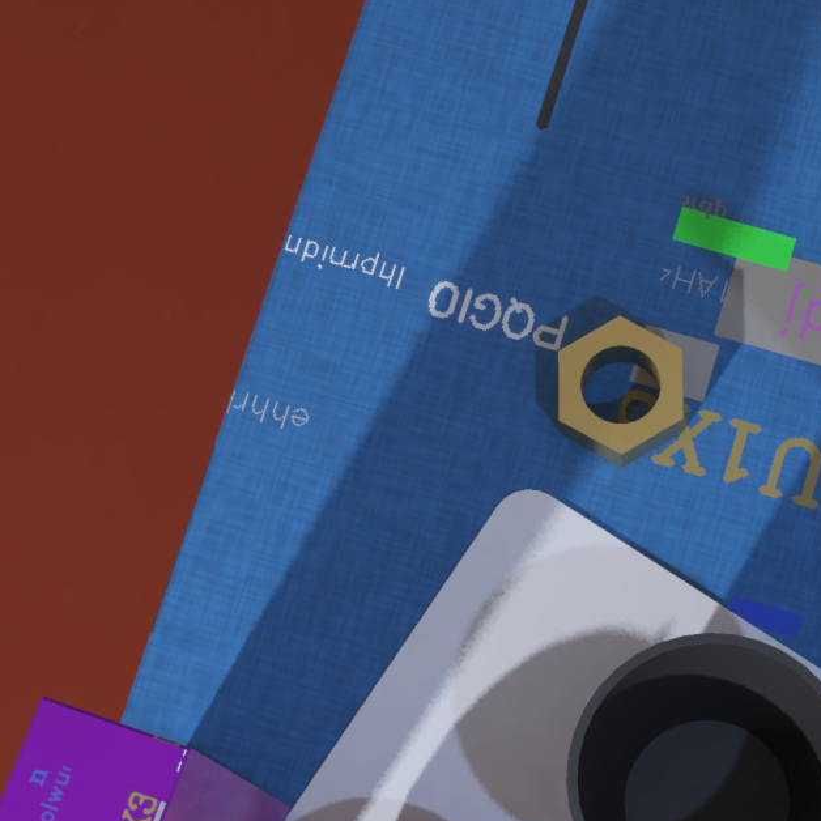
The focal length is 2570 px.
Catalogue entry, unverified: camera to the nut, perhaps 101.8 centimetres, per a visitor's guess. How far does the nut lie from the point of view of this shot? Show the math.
Actual span ≈ 3.8 cm
Edges: (558, 393), (681, 390)
Span in the image = √((681 - 558)² + (393 - 390)²) = 123 px
Depth = focal length · actual span / span in the image = 2570 · 3.8 / 123 = 79.4 cm
